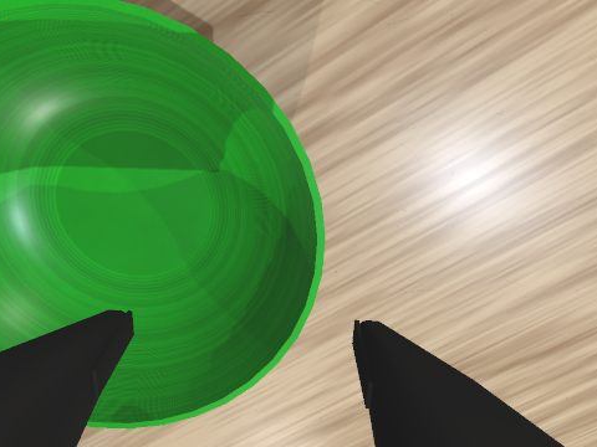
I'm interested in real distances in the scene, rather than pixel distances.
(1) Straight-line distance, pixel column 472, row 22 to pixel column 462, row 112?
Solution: 1.5 inches
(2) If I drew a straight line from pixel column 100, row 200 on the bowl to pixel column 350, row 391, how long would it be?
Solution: 6.6 inches
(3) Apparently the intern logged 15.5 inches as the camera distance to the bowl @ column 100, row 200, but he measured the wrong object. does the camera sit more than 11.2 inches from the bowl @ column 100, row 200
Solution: No
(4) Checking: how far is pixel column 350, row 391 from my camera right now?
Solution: 10.5 inches
